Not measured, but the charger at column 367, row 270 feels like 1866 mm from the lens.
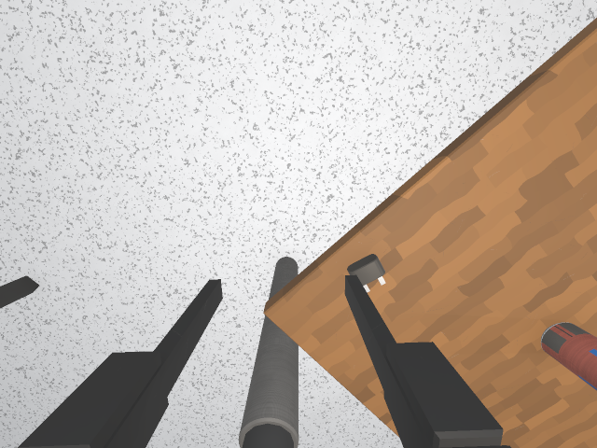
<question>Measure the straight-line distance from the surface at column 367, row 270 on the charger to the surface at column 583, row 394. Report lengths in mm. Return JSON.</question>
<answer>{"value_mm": 406}</answer>
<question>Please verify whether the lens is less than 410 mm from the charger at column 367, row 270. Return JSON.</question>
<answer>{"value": true}</answer>
